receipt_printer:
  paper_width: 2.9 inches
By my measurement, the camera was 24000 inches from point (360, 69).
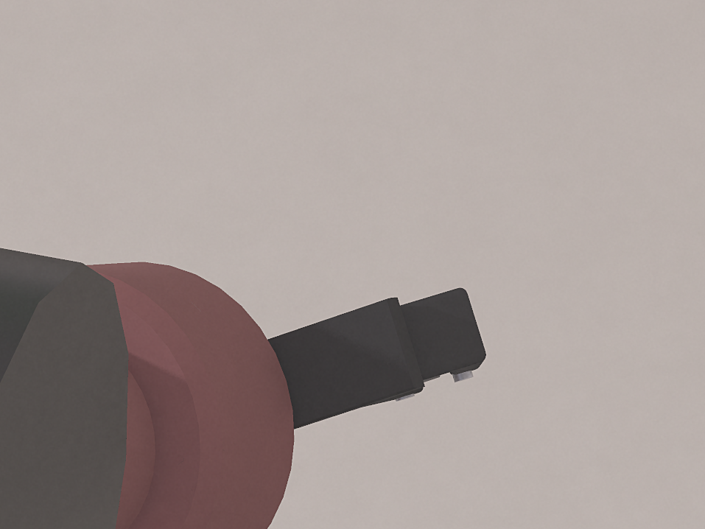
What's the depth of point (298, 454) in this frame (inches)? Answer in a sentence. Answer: It's about 77.7 inches away.
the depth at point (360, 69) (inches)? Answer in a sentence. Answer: That 24000 inches doesn't fit this picture. I'd estimate 88.9 inches.
